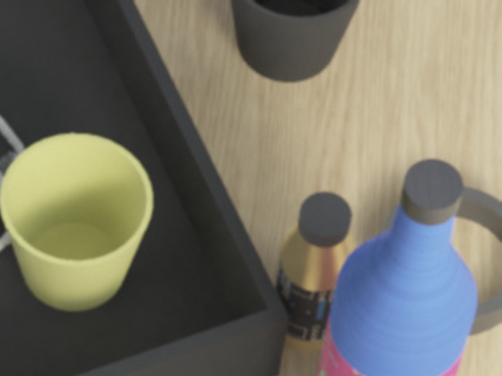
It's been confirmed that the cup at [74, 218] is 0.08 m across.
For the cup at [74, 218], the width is 0.08 m.
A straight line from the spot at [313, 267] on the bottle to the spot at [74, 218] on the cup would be 0.16 m long.
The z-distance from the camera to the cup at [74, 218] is 1.62 m.
